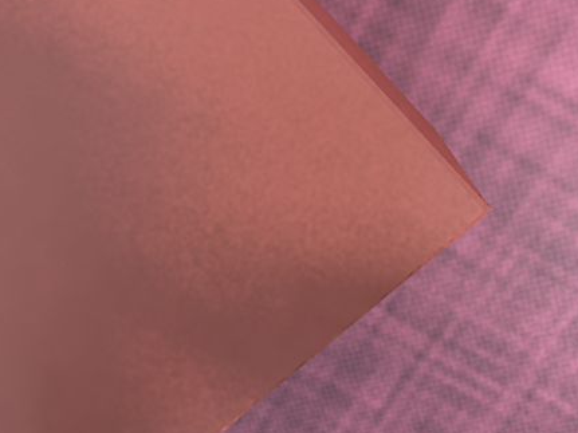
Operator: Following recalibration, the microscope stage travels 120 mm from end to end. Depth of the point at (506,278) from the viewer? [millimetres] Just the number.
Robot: 171
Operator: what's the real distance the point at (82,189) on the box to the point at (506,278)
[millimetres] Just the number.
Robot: 116
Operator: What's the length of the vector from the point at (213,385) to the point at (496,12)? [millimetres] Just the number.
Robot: 107
